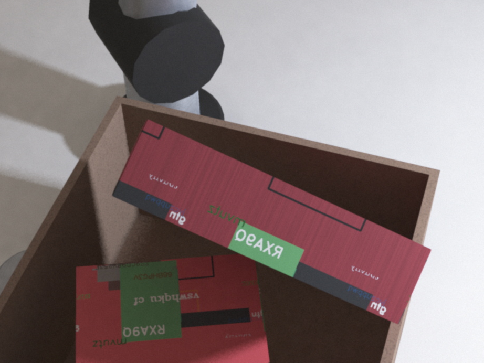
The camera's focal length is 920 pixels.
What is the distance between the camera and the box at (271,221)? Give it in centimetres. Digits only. 60.8
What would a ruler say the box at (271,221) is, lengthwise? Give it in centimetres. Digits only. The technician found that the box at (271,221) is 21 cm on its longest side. 21
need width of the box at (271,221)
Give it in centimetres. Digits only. 5.5
